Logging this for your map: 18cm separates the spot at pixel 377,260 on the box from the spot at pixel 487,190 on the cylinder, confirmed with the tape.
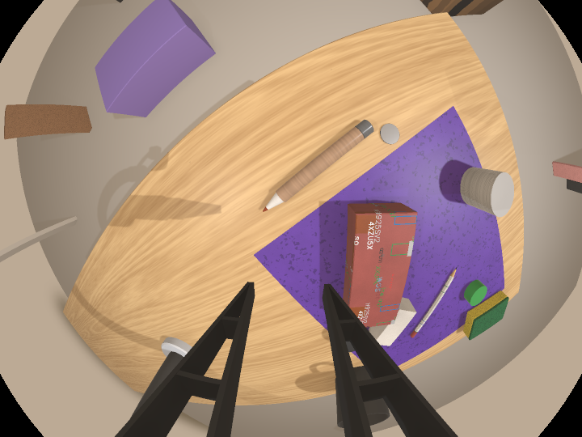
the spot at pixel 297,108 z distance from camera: 23cm
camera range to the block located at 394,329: 27cm
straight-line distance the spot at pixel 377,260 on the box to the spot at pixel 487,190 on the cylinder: 18cm
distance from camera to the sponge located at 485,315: 26cm
